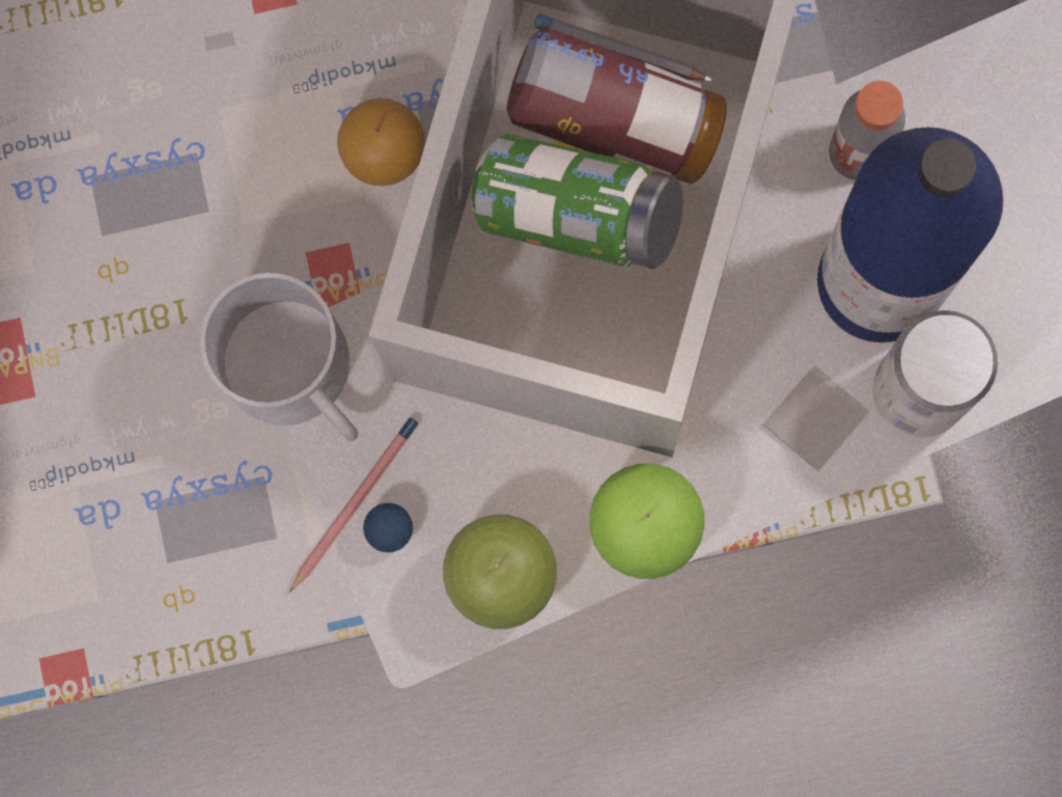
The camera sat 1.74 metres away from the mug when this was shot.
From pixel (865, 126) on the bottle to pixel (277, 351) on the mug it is 0.48 metres.
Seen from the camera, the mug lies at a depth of 1.74 metres.
